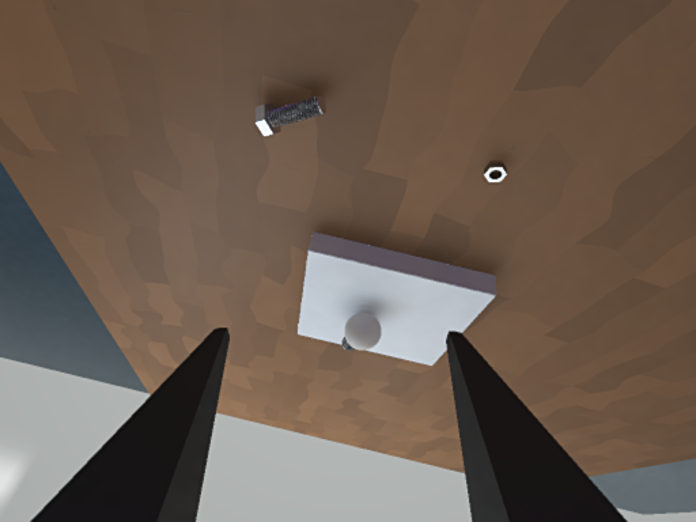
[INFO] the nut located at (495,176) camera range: 28.5 cm.
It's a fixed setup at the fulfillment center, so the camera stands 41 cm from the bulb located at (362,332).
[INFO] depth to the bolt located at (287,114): 26.5 cm.
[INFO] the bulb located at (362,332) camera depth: 41 cm.
